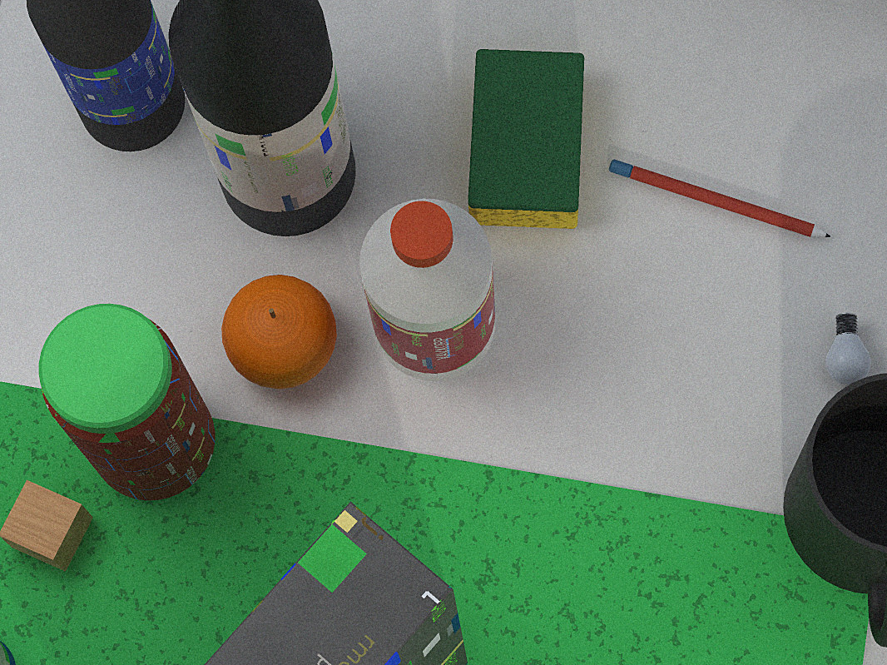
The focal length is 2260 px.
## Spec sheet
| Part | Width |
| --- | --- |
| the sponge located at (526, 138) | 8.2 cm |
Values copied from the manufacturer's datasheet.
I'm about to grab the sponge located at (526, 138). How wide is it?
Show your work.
True size ≈ 8.2 cm (from the question)
Answer: 8.2 cm
